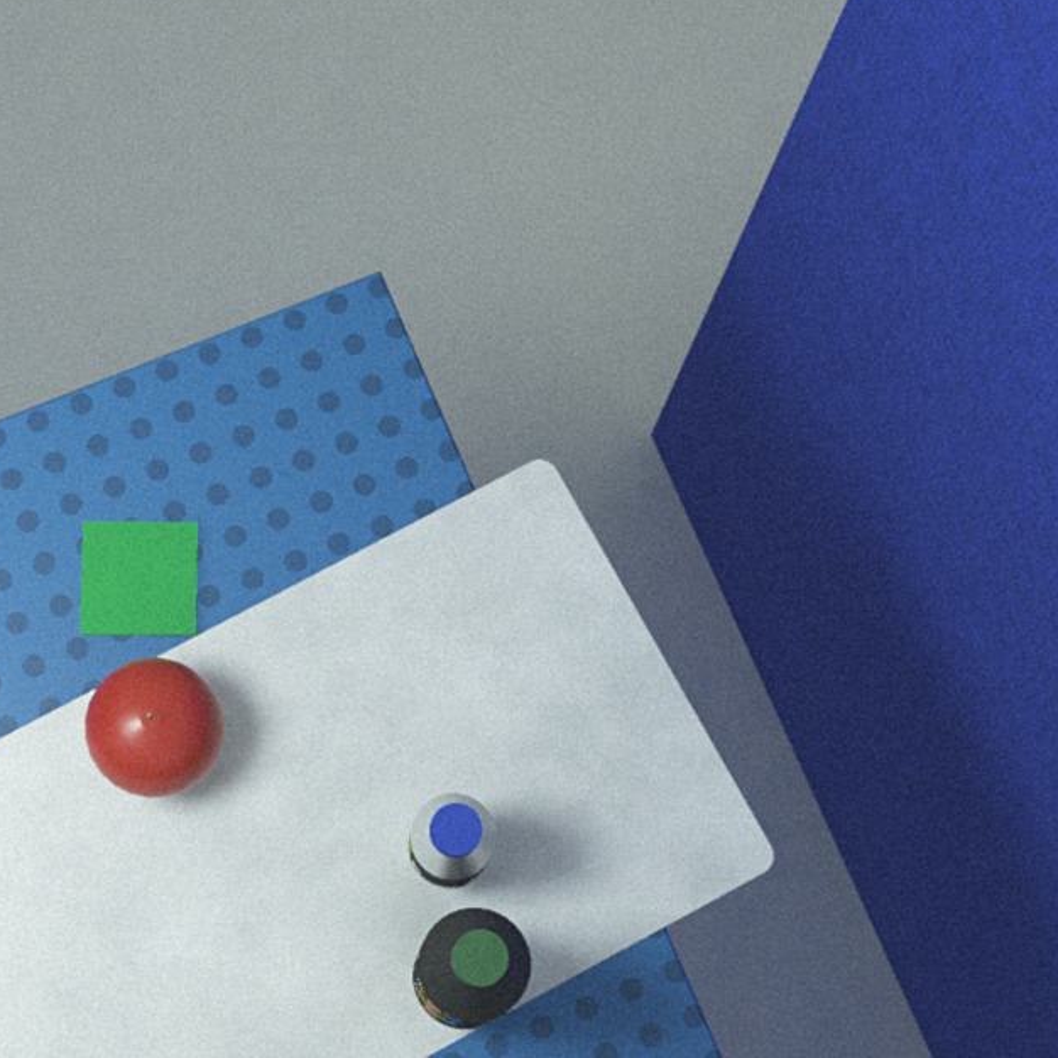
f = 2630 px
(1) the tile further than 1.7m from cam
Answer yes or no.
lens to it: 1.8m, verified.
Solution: yes
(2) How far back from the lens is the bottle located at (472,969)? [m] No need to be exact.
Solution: The camera is 1.5m from the bottle located at (472,969).
